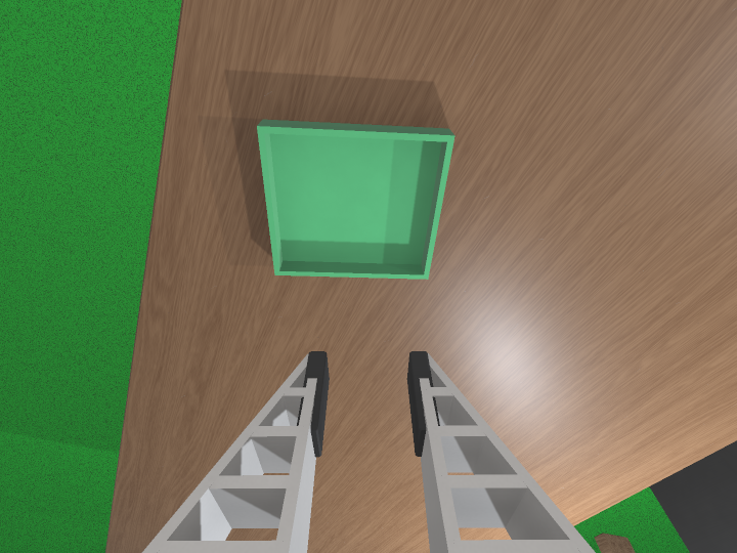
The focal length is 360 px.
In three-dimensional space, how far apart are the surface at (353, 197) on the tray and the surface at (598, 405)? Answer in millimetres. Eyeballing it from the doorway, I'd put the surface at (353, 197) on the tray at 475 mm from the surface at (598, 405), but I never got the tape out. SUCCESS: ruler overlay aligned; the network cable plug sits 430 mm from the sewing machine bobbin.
512 mm.
